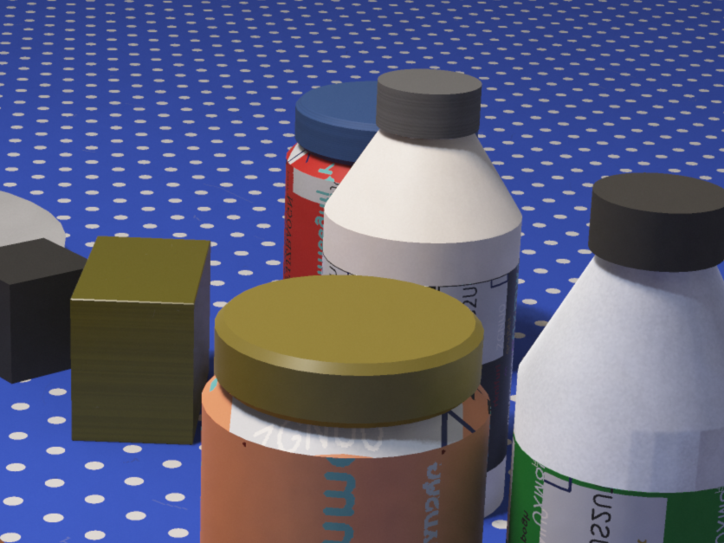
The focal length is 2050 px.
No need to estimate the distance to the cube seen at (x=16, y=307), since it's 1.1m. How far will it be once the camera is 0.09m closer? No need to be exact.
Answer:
1.01m
